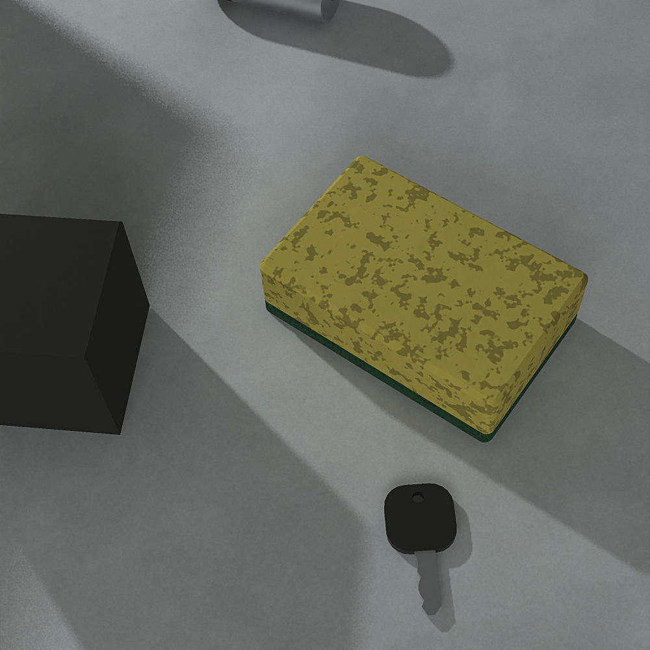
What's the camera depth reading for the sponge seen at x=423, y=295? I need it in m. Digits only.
0.379

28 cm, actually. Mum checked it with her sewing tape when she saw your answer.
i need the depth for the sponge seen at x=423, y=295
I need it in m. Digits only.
0.28

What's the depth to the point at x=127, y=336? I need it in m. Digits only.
0.287

